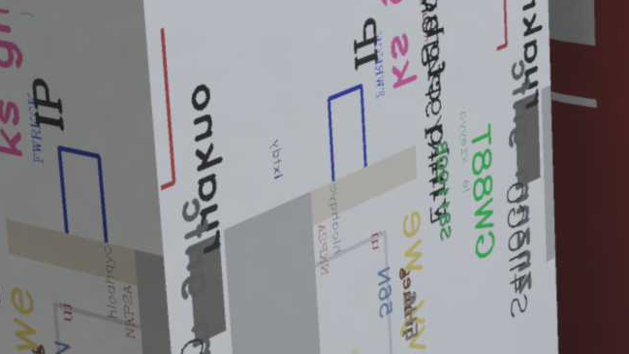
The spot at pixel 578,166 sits 423 millimetres from the camera.
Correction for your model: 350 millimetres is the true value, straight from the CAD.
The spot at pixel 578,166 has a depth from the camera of 350 millimetres.
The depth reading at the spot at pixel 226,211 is 277 millimetres.
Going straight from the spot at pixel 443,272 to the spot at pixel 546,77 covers 29 millimetres.
